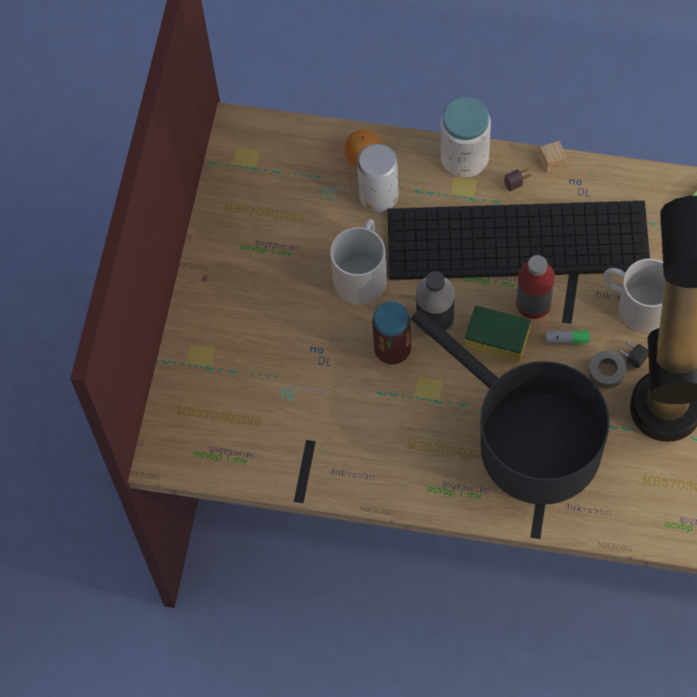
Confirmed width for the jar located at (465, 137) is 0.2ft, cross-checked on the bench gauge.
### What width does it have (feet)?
0.2

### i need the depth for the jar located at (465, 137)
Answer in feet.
8.2

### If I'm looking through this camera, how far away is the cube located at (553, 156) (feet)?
8.4

